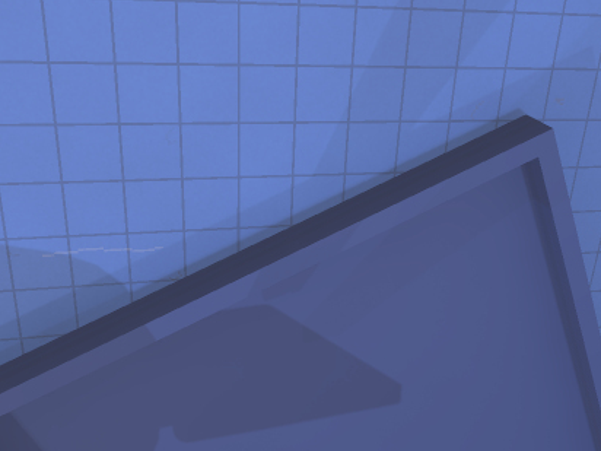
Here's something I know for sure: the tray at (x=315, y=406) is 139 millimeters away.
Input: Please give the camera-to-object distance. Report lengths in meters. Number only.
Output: 0.139
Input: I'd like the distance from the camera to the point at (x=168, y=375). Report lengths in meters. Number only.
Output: 0.129
